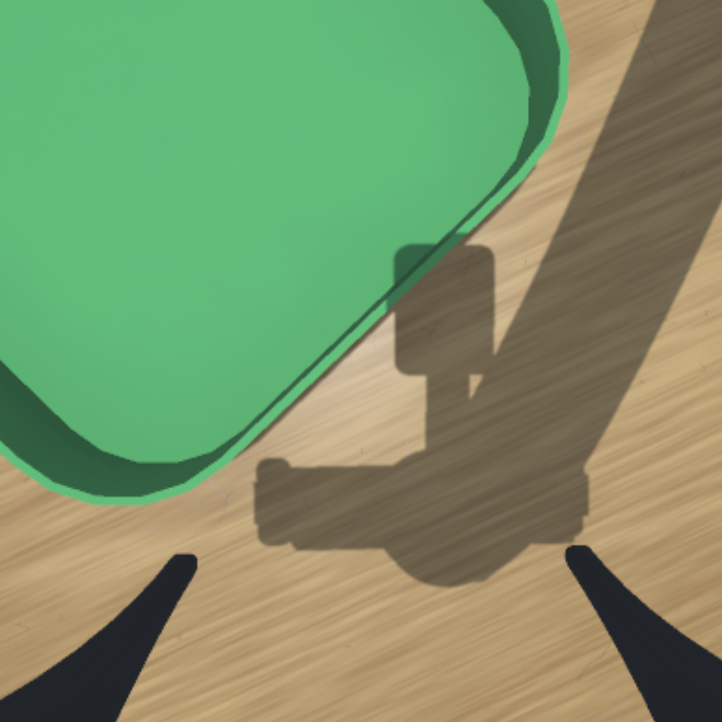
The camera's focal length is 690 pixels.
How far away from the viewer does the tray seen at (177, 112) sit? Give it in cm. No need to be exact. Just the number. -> 23
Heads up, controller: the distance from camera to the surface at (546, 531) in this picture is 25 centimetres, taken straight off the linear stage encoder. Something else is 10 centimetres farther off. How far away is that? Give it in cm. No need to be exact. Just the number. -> 35
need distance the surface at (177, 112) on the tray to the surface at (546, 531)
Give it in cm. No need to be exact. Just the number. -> 19
